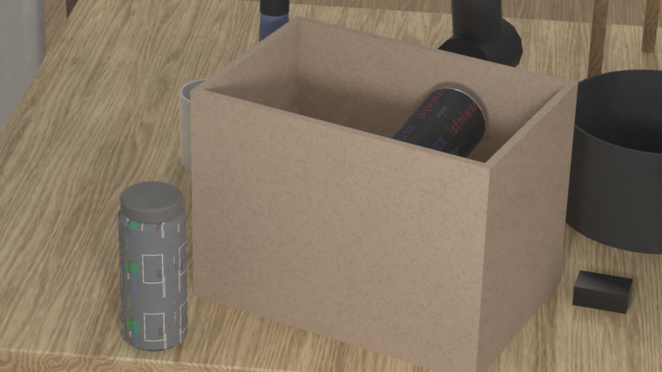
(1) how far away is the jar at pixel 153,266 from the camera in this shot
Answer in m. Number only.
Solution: 1.74
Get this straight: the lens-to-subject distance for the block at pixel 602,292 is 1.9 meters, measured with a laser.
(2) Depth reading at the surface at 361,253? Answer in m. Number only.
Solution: 1.79
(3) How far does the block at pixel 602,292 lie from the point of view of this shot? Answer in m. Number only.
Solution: 1.9
